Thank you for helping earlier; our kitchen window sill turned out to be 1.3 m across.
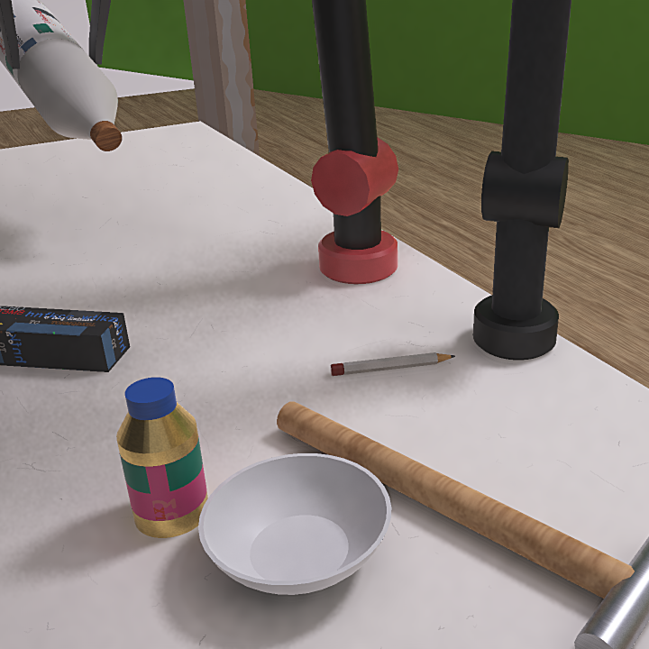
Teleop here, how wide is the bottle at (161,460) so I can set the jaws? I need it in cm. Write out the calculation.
Distance from the camera ≈ 51.1 cm
Endpoints: (122, 465), (200, 449)
Span in pixels = √((200 − 122)² + (465 − 449)²) = 80 px
Focal length ≈ 790 px
Real span = distance from the camera × span in pixels ÷ focal length = 51.1 × 80 ÷ 790 = 5.2 cm
